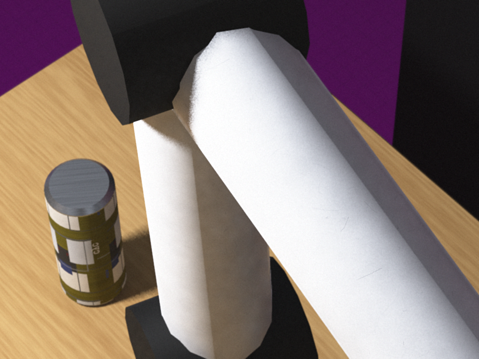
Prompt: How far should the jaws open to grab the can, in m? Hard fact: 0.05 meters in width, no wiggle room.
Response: 0.05

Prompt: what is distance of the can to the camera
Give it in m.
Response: 1.24

